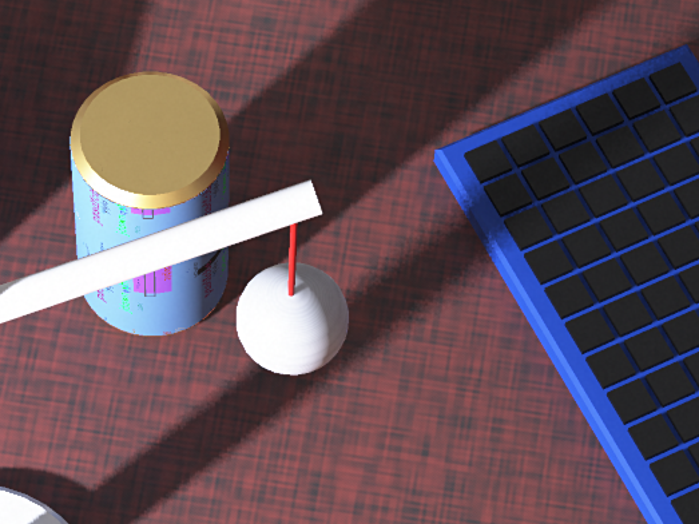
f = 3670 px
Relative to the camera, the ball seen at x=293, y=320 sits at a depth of 1.37 m.
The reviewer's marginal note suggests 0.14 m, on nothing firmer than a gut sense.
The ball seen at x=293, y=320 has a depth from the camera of 1.37 m.
